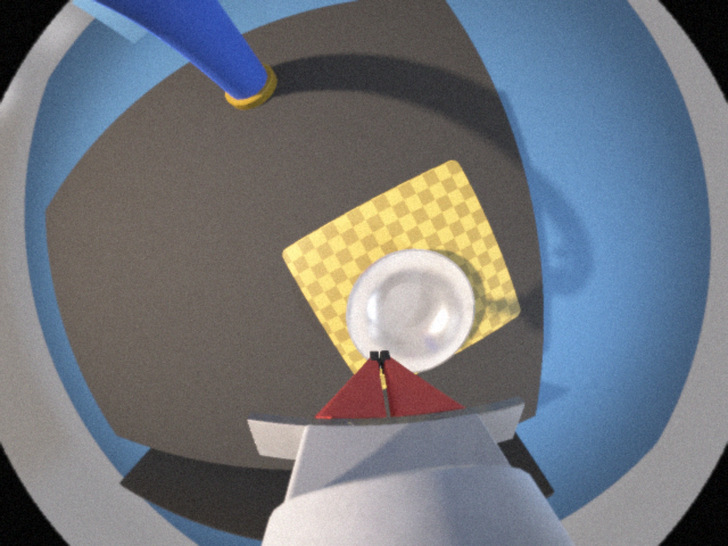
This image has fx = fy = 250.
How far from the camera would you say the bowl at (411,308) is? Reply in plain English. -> I'd estimate 362mm.
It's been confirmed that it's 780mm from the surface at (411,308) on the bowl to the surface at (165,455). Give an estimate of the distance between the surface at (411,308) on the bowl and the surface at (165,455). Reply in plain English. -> It comes to 780mm.
